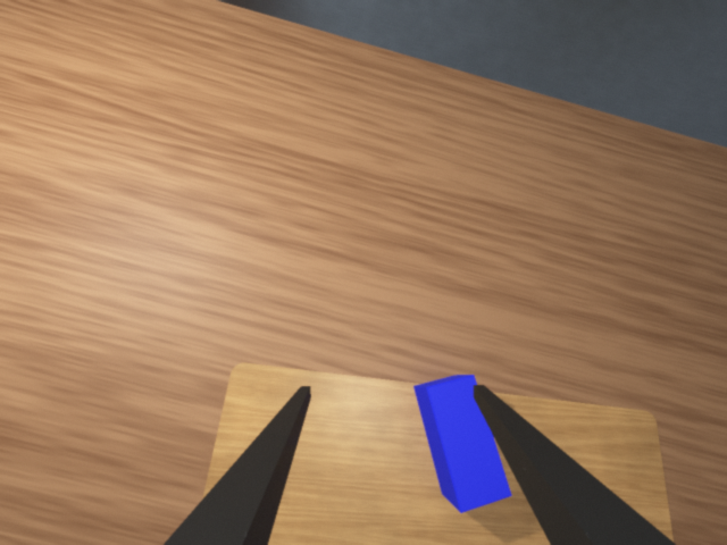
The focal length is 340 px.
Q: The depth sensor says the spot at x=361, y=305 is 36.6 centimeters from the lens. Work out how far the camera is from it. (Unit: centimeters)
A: 36.6 cm.
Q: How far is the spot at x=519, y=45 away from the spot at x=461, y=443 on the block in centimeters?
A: 171.1 cm.
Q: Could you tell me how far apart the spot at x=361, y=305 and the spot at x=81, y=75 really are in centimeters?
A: 44.2 cm.
